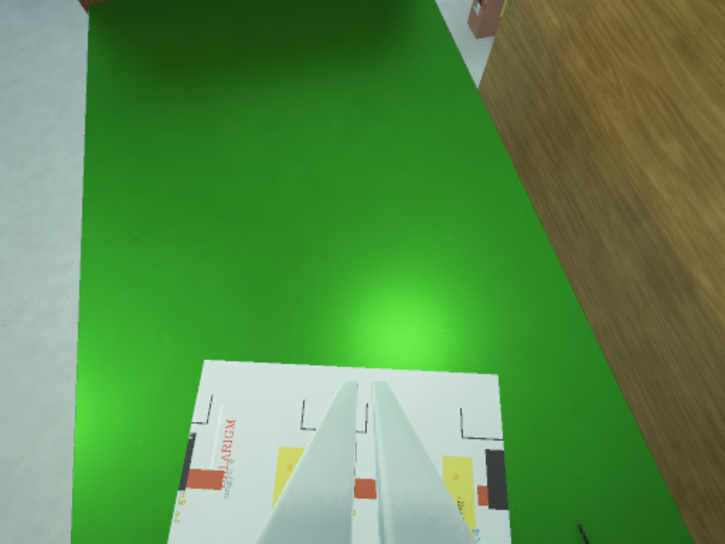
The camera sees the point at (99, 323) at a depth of 40 centimeters.
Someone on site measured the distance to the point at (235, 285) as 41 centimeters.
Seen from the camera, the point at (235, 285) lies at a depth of 41 centimeters.
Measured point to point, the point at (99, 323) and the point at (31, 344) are 117 centimeters apart.
